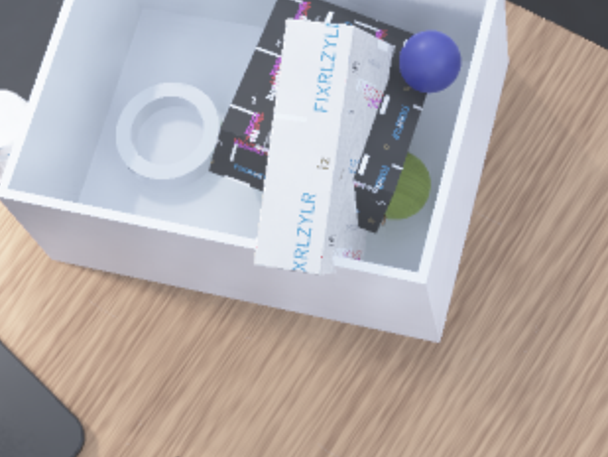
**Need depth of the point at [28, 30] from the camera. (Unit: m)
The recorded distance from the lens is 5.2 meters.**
5.2 meters

